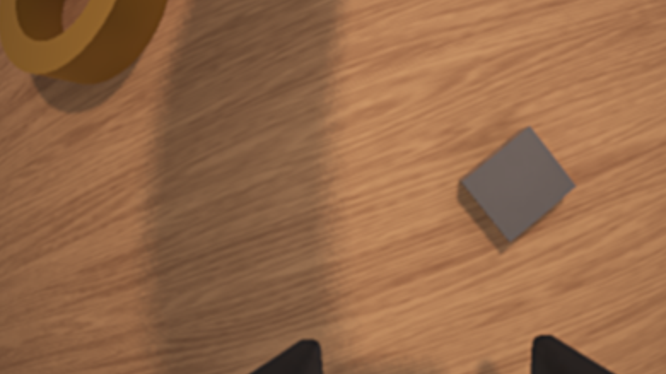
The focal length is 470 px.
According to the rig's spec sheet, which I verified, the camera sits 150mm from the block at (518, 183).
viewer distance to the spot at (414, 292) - 177mm
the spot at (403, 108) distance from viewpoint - 174mm
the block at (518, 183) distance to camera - 150mm
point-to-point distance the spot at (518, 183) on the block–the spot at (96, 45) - 169mm
